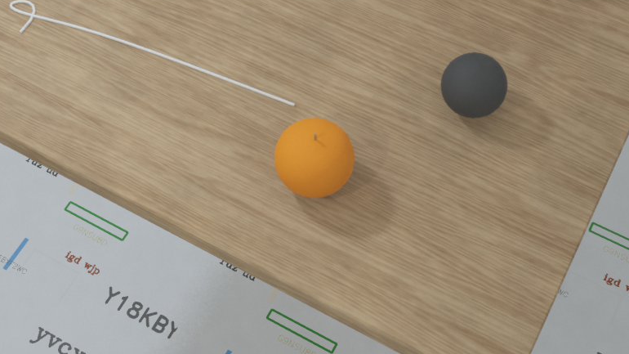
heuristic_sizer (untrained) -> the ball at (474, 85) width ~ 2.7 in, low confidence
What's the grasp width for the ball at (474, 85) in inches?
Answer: roughly 2.6 in
